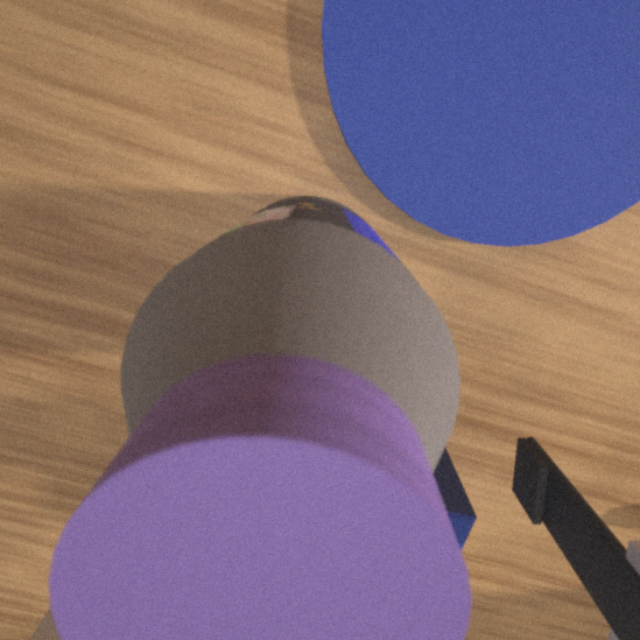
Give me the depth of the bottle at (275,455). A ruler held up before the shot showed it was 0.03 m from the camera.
0.03 m
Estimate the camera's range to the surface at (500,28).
0.12 m
